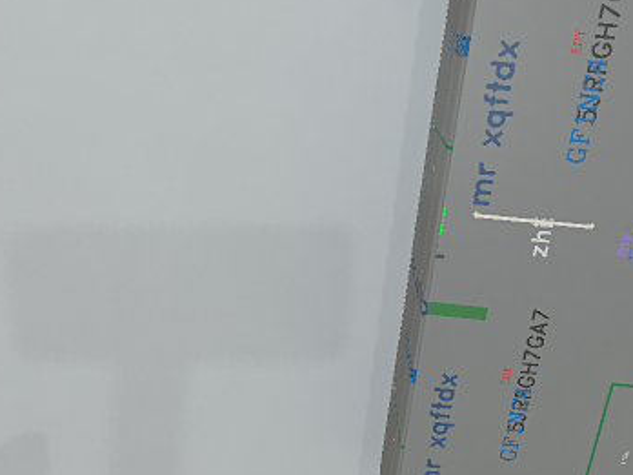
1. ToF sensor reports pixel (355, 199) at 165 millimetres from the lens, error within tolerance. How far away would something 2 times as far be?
330 millimetres
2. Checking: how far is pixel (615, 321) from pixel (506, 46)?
~58 millimetres
